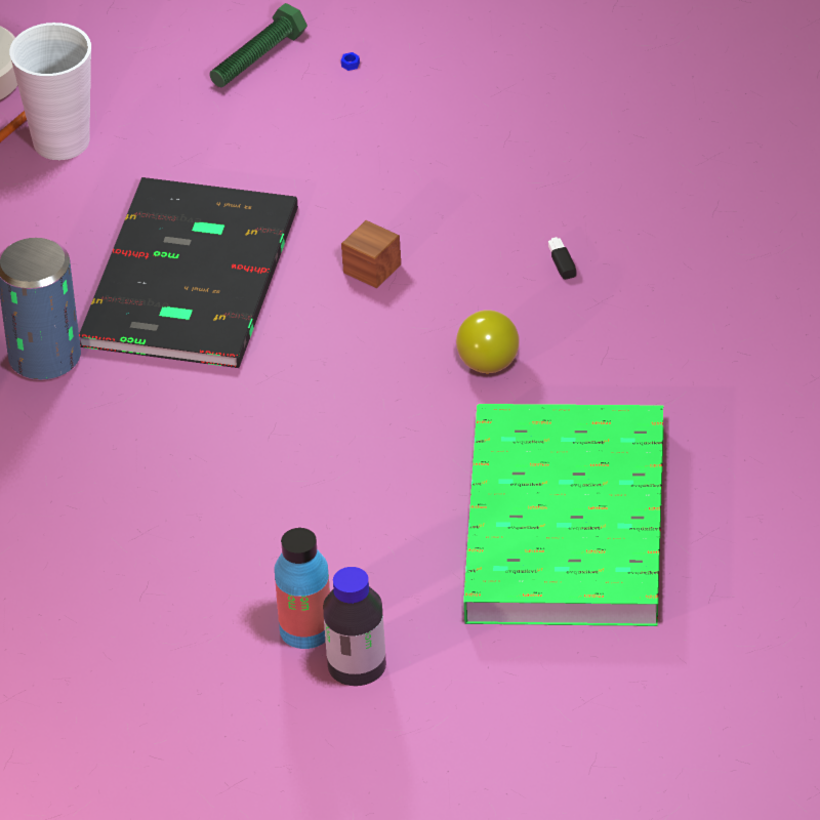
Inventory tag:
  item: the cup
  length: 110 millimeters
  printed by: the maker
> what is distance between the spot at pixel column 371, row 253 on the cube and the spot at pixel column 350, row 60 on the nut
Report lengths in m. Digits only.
0.27
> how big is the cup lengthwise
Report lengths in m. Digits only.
0.11
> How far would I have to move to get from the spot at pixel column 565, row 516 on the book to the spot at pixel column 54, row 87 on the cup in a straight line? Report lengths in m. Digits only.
0.59
